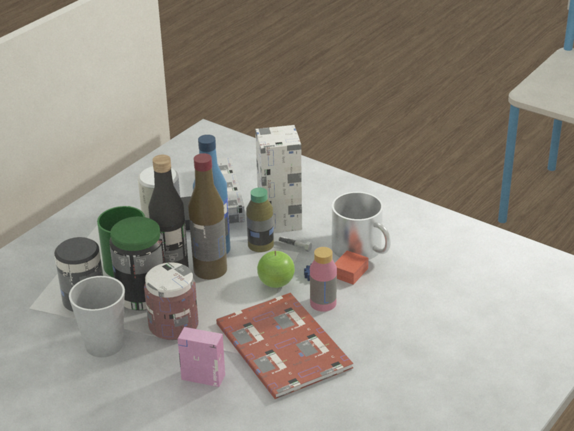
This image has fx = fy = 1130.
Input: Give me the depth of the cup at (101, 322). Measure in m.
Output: Its depth is about 1.76 m.
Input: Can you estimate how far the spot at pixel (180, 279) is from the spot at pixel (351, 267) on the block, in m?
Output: roughly 0.32 m
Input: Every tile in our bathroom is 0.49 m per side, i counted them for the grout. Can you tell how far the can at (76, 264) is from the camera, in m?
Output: That's 1.84 m.
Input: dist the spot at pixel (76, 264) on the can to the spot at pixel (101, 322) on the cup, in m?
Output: 0.13 m
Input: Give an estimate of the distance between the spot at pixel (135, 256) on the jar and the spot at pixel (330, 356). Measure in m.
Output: approx 0.36 m
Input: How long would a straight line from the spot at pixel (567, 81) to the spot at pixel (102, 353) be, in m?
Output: It's about 2.13 m.
